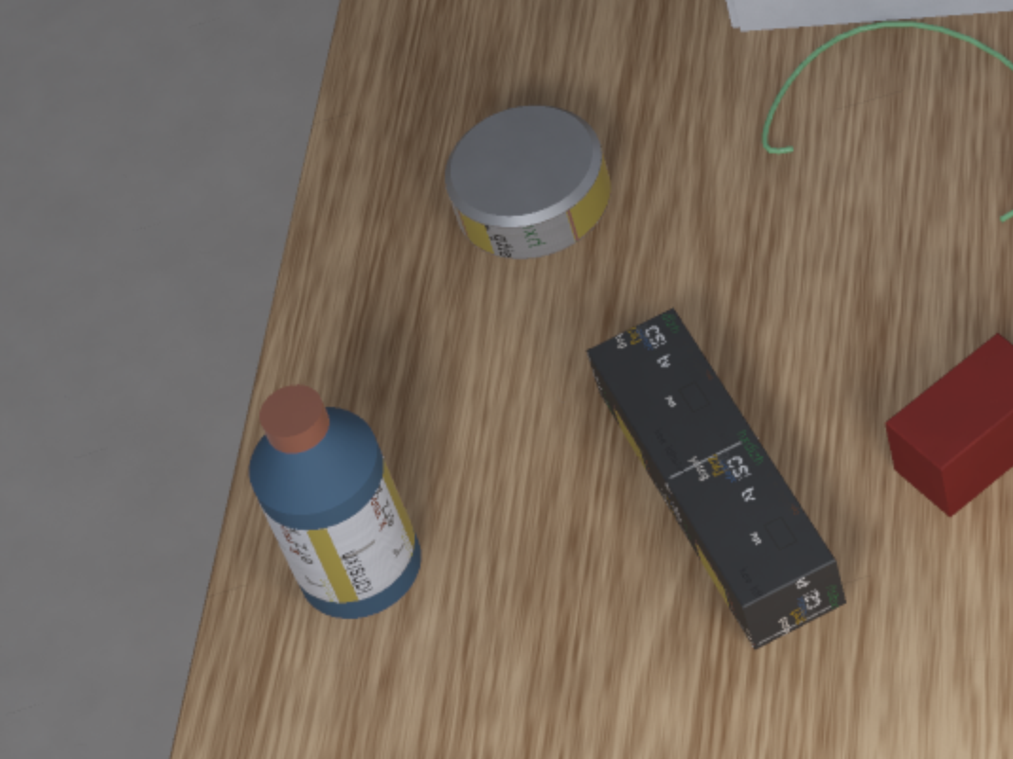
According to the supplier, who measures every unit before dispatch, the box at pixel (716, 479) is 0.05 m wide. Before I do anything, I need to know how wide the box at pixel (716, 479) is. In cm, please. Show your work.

Actual span ≈ 5.0 cm (your figure)
No estimate is needed, so the answer is 5.0 cm.
